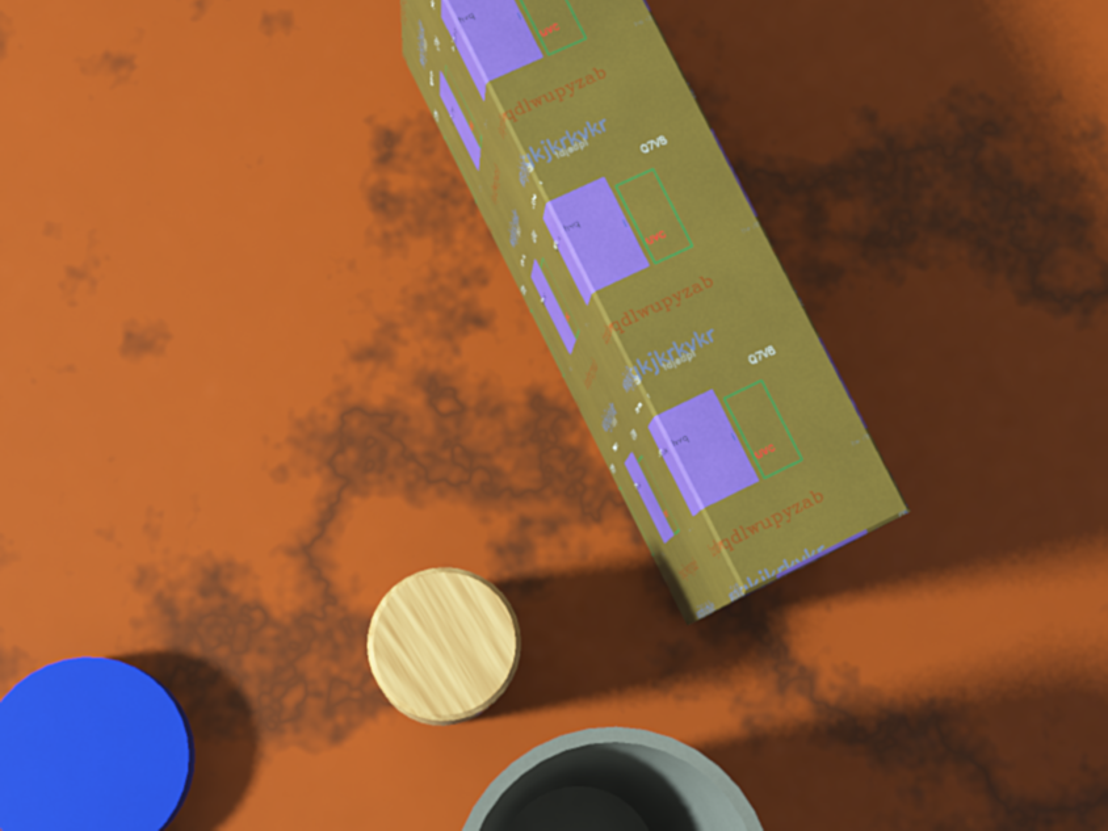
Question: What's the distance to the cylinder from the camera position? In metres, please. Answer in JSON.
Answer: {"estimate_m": 0.432}

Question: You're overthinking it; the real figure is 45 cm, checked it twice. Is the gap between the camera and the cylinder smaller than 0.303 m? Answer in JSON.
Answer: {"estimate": false}

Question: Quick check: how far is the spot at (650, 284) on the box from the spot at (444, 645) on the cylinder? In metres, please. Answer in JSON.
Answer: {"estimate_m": 0.098}

